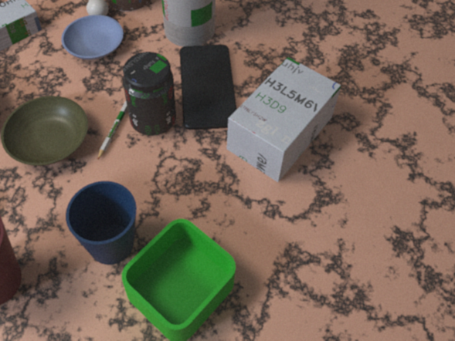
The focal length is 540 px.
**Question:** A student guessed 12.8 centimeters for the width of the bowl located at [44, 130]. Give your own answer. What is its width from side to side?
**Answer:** 10.6 centimeters

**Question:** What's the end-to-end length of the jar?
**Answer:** 10.7 centimeters

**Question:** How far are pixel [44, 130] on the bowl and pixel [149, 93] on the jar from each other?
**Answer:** 16.3 centimeters

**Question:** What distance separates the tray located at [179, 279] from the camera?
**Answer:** 57.6 centimeters

